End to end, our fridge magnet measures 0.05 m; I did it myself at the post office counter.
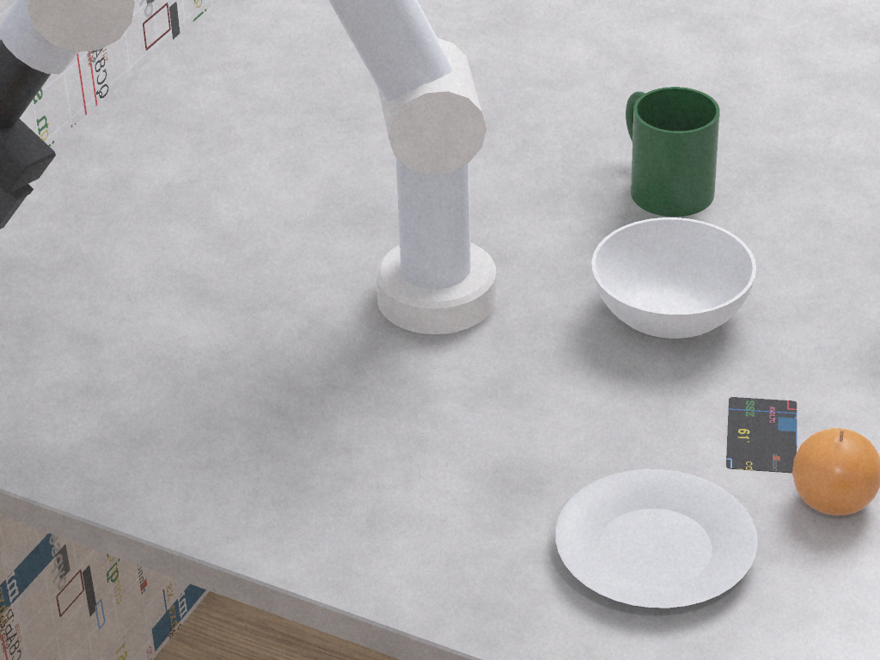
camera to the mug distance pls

1.93 m

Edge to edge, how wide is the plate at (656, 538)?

0.15 m

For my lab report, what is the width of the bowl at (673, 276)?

0.13 m

